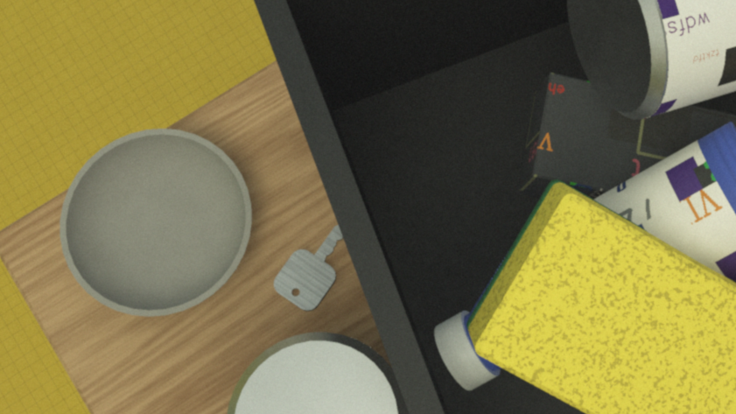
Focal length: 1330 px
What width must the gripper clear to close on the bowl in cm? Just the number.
9.1
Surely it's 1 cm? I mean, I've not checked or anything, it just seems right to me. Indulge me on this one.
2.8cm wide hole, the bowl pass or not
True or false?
false
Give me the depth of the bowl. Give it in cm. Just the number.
66.4
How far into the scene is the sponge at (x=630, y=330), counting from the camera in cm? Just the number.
48.1
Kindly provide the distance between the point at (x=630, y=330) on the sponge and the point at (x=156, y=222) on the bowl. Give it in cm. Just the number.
28.6
